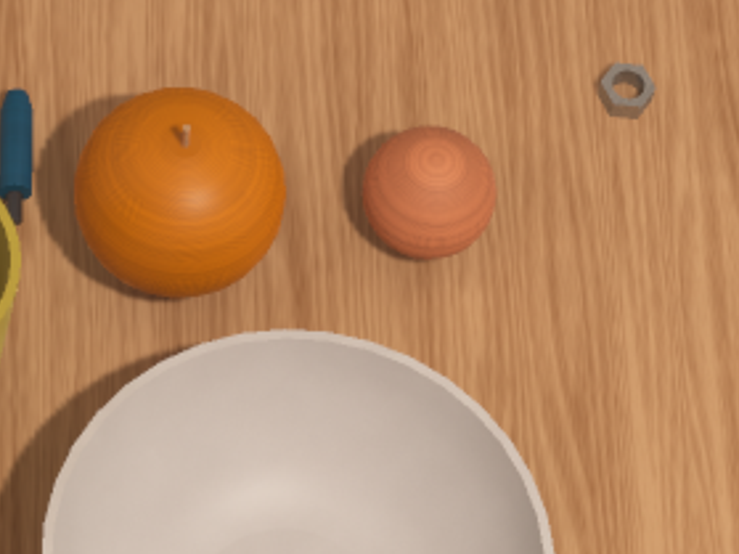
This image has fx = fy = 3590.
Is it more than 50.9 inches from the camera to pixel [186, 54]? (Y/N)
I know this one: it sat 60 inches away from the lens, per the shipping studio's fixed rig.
Y.
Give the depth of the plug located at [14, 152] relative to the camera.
About 58.2 inches.
